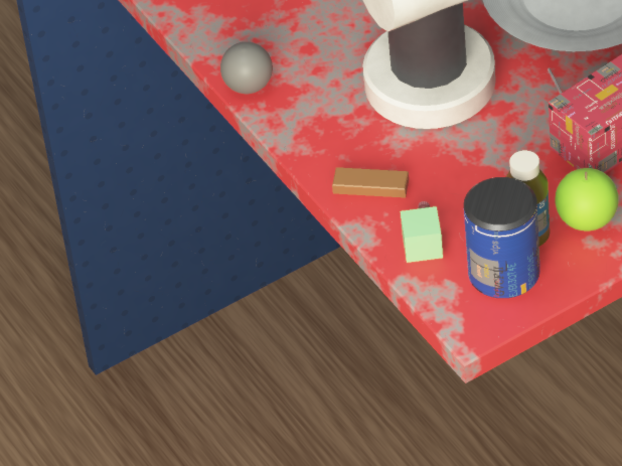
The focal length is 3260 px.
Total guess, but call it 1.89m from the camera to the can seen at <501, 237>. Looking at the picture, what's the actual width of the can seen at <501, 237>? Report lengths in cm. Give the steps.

Depth ≈ 327.3 cm
Opposite edges: (466, 239), (537, 236)
Size in pixels = sqrt((537 - 466)^2 + (239 - 236)^2) = 71 px
Real size = depth * size in pixels / focal length = 327.3 * 71 / 3260 = 7.1 cm
